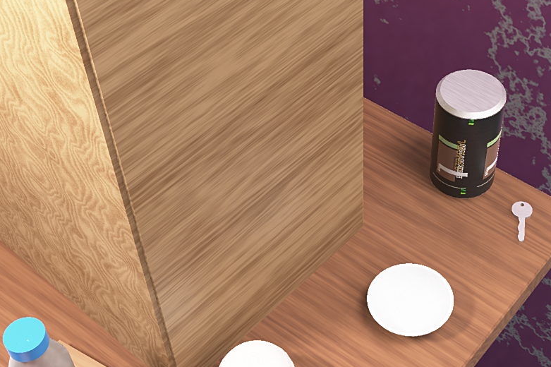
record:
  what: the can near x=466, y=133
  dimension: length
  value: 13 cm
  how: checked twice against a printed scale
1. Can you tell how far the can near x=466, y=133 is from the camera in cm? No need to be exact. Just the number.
90
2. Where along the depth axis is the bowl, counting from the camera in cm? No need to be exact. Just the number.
89
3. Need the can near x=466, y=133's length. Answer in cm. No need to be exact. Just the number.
13
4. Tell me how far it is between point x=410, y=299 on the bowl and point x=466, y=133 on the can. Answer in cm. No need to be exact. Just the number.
16
